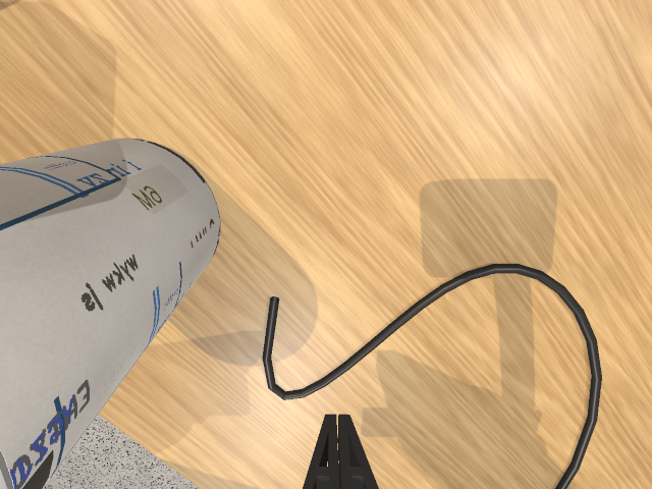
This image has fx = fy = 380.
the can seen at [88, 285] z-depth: 3.1 in
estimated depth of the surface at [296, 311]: 7.2 in
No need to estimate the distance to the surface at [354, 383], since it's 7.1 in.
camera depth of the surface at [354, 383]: 7.1 in
